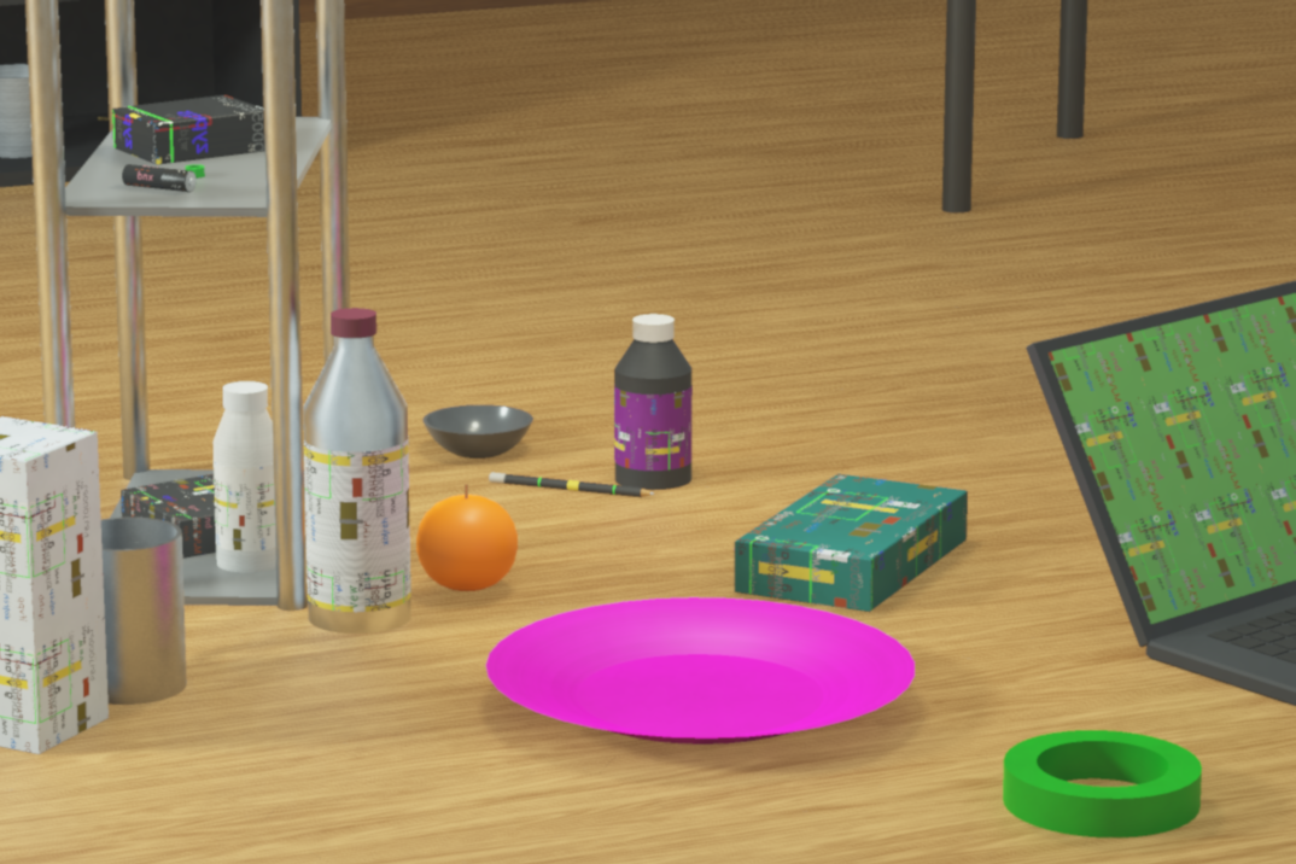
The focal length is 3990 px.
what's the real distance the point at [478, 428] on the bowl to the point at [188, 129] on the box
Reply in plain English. Approximately 0.43 m.
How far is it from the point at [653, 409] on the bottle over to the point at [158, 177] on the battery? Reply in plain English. Estimated: 0.45 m.
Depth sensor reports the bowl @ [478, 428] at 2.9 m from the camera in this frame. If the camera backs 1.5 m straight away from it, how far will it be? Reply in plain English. That would be 4.4 m.
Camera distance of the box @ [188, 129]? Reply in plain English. Depth: 2.59 m.
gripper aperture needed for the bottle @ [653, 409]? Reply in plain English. 0.05 m wide.
